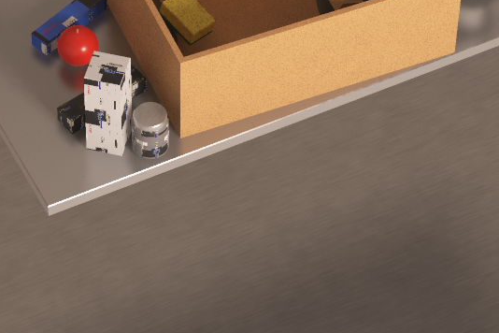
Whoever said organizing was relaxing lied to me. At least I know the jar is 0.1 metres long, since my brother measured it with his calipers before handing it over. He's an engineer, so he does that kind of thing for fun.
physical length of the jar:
0.1 metres
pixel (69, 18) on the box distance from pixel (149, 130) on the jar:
0.3 metres
